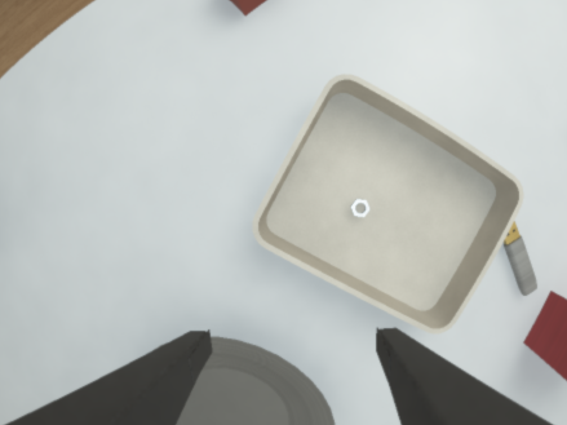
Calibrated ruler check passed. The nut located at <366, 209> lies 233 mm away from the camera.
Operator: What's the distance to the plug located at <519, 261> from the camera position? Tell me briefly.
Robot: The depth is 223 mm.
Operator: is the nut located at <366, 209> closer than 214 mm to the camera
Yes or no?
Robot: No.
